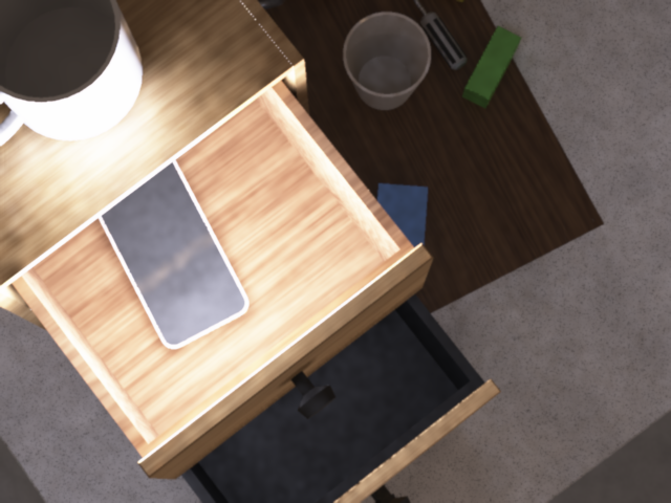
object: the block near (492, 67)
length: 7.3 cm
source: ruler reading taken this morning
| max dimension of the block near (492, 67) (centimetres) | 7.3 |
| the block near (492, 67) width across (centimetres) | 2.5 |
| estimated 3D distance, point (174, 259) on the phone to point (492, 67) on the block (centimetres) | 52.9 |
